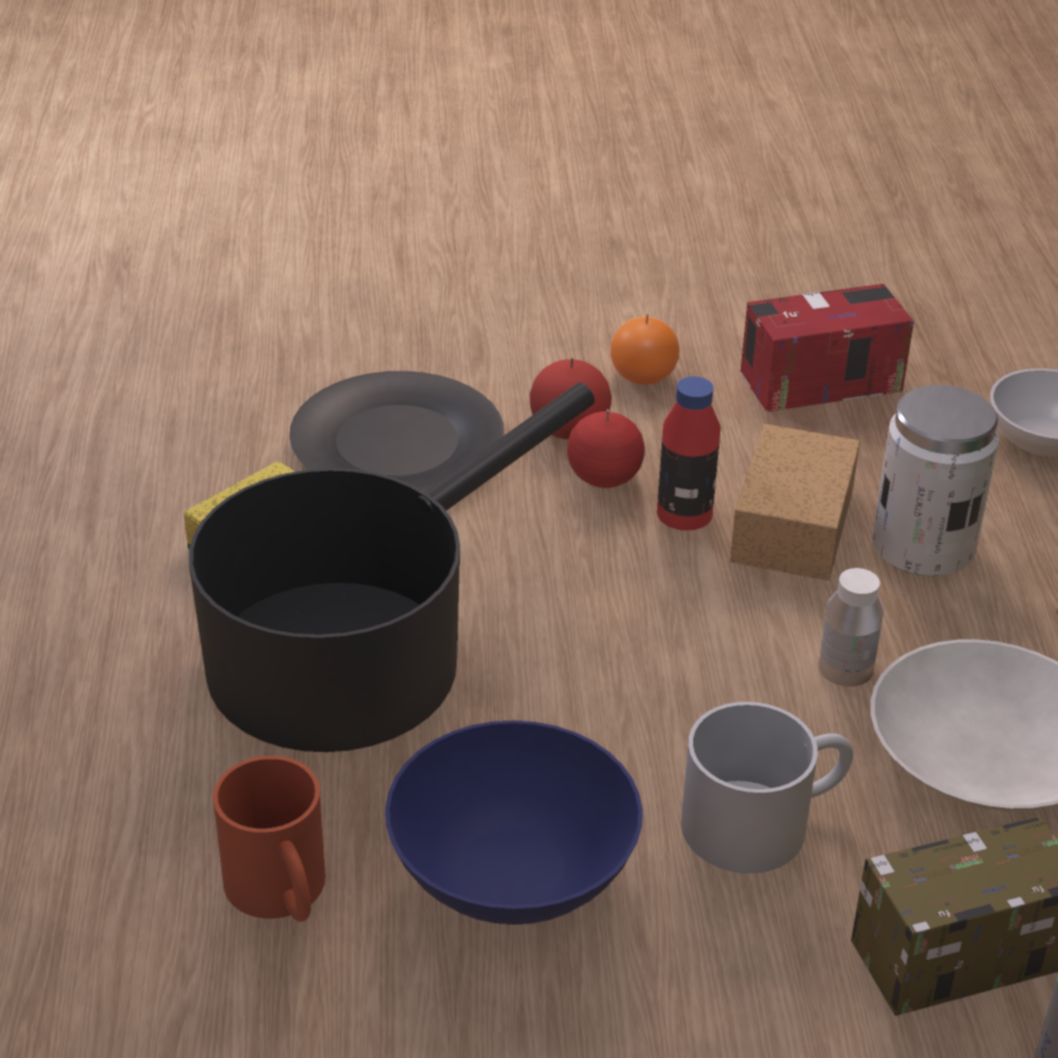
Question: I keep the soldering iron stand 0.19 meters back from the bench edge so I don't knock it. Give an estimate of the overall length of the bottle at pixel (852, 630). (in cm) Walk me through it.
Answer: Depth ≈ 149.4 cm
Edge pixels: (842, 684), (861, 569)
Size in pixels = sqrt((861 - 842)^2 + (684 - 569)^2) = 117 px
Focal length ≈ 1970 px
True size = depth * size in pixels / focal length = 149.4 * 117 / 1970 = 8.9 cm
